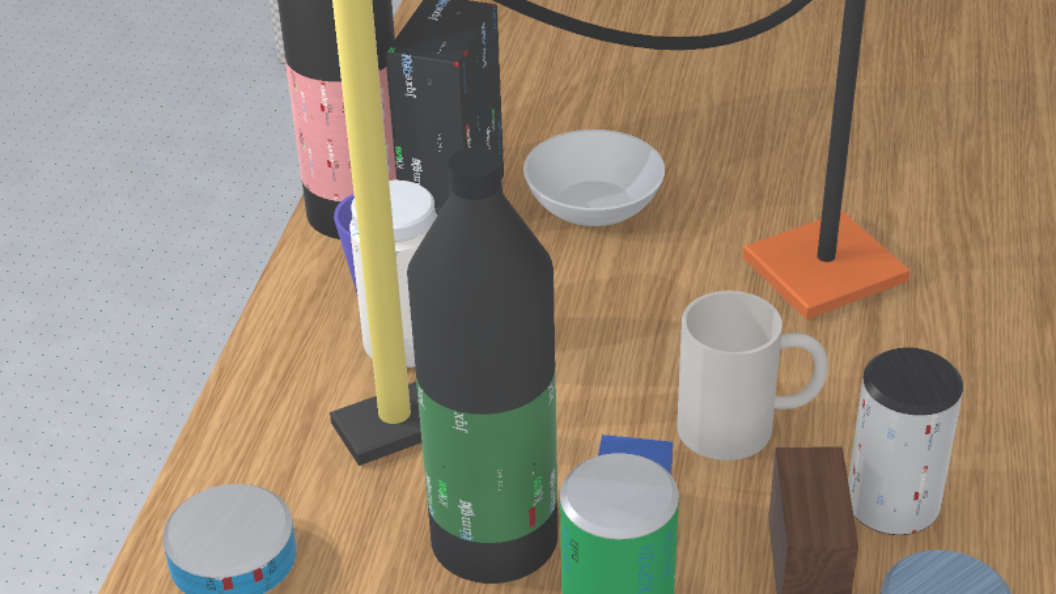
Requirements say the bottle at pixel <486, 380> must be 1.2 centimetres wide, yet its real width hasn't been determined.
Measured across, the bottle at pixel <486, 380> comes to 8.4 centimetres.
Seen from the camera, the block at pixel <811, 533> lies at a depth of 108.7 centimetres.
